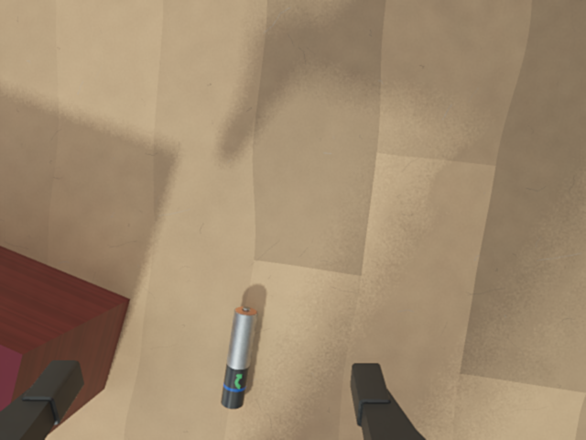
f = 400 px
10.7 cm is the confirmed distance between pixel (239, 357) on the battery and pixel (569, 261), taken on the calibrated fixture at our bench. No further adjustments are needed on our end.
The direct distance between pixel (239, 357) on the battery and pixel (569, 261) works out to 10.7 cm.
